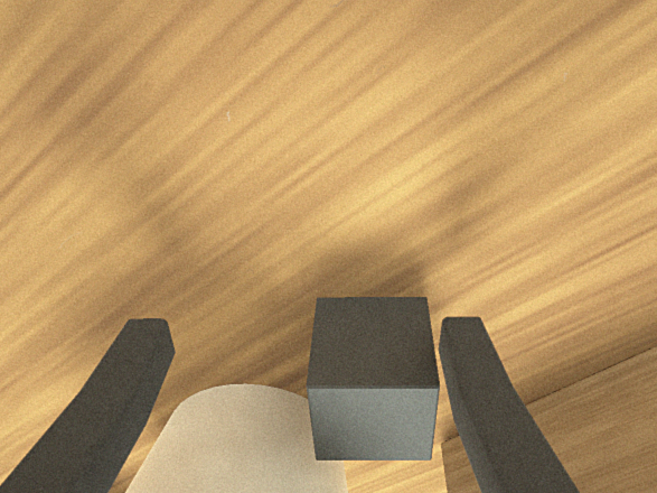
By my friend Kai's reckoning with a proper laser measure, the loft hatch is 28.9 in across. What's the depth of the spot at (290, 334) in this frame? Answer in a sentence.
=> Along the camera's viewing axis, the spot at (290, 334) is 6.1 in out.
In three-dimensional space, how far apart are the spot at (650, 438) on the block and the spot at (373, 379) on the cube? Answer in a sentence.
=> Measured point to point, the spot at (650, 438) on the block and the spot at (373, 379) on the cube are 3.3 in apart.
